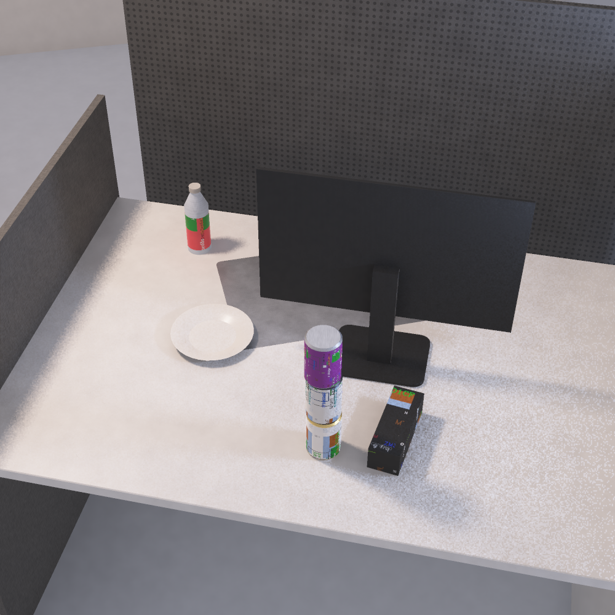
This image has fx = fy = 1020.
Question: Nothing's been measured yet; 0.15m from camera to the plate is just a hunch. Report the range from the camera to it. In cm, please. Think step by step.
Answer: Physical size: about 19.6 cm
Endpoints: (170, 332), (253, 332)
Apparent size = 253 - 170 = 83 px
Depth = focal length * physical size / apparent size = 1020 * 19.6 / 83 = 240.9 cm
